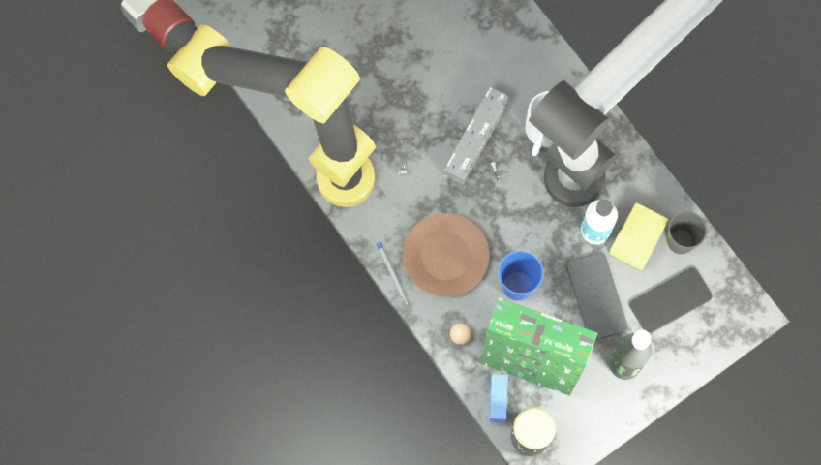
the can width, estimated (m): 0.07
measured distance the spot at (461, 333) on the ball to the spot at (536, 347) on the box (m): 0.3
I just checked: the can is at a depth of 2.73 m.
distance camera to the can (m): 2.73
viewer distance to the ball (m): 2.85
